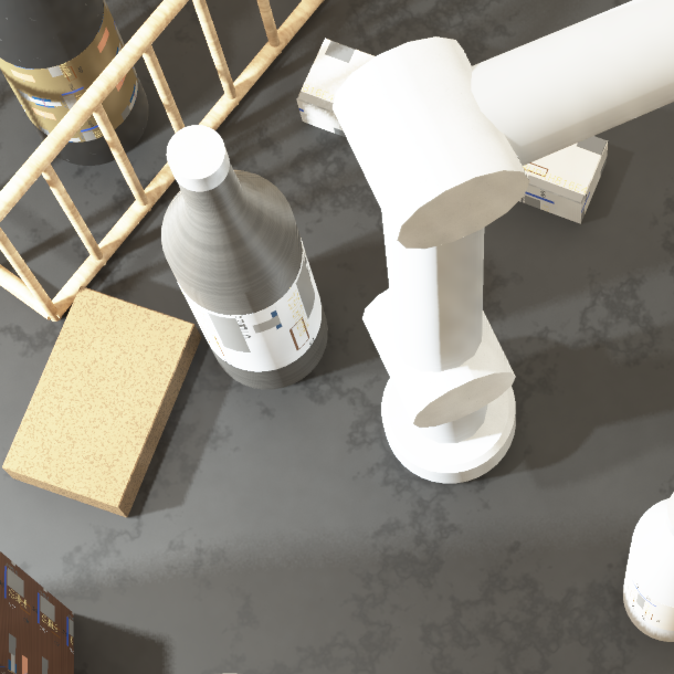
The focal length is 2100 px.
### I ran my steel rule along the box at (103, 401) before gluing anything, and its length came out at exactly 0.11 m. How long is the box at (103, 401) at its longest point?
0.11 m

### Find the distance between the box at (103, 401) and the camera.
1.11 m

